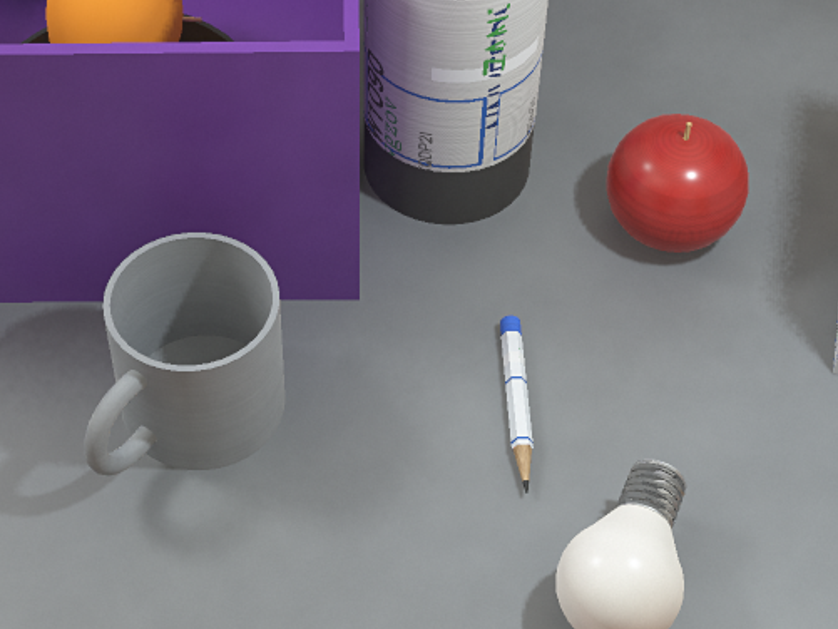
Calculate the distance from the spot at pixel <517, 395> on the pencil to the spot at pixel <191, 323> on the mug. ~16 cm
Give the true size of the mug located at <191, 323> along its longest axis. ~10.7 cm
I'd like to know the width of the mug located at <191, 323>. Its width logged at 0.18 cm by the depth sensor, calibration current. About 7.5 cm, going by the photo. Is 0.18 cm a typo?
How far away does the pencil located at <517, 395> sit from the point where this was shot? ~82.2 cm
